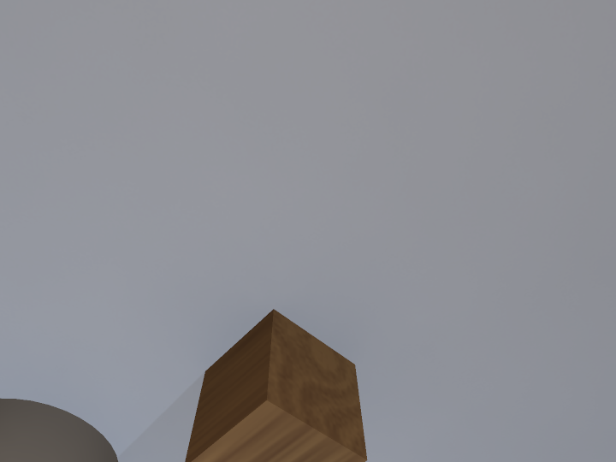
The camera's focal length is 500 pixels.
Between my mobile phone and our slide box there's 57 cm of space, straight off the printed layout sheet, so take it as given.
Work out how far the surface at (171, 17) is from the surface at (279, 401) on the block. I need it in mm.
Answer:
87 millimeters
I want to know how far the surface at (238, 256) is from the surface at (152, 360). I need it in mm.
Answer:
47 millimeters
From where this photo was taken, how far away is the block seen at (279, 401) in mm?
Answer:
115 millimeters
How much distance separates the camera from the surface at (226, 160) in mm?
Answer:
117 millimeters
